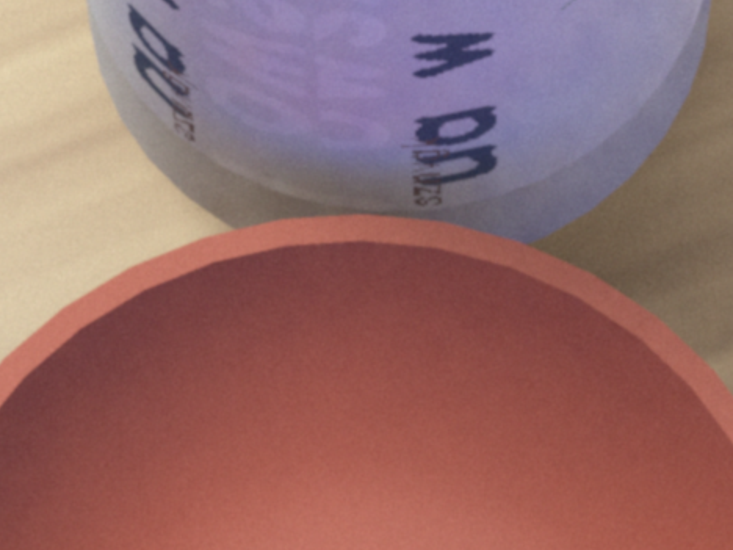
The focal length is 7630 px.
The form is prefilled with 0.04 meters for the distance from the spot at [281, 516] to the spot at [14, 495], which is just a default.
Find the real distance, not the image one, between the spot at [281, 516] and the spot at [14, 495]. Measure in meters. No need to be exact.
0.03 meters
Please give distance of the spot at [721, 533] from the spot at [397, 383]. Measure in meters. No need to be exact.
0.04 meters
